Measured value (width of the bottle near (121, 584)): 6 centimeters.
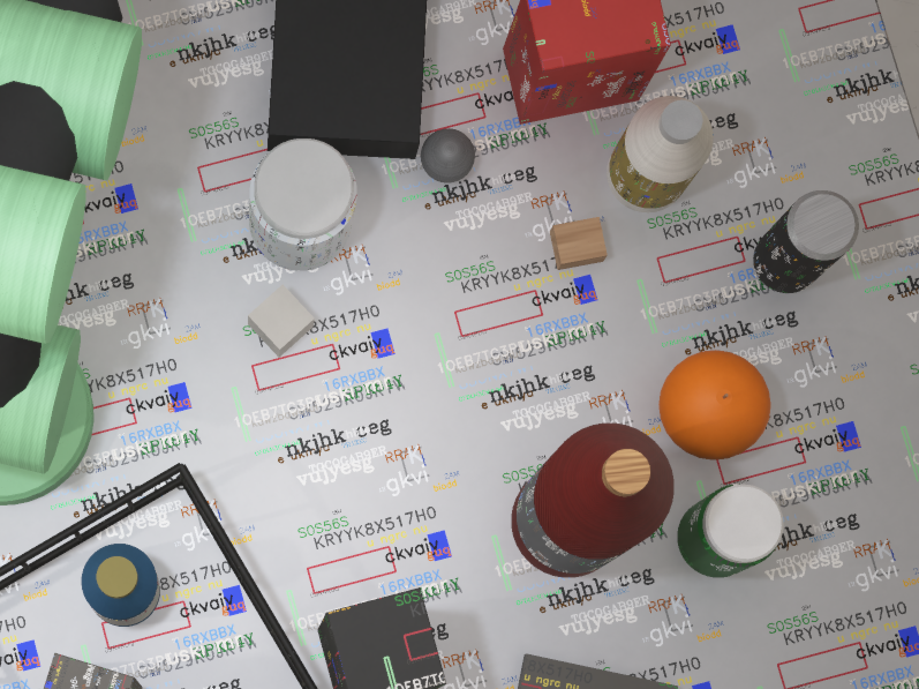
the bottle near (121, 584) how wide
6 centimeters

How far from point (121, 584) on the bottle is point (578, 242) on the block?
50 centimeters

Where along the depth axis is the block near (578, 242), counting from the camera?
220 centimeters

